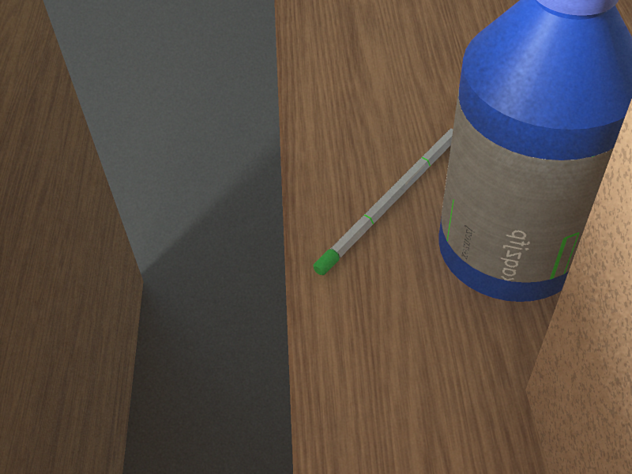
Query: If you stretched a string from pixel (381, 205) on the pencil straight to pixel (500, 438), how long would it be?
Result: 127 mm
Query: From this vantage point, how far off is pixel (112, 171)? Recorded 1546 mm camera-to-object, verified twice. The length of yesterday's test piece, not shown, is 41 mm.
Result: 1546 mm
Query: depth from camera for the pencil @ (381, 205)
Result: 376 mm
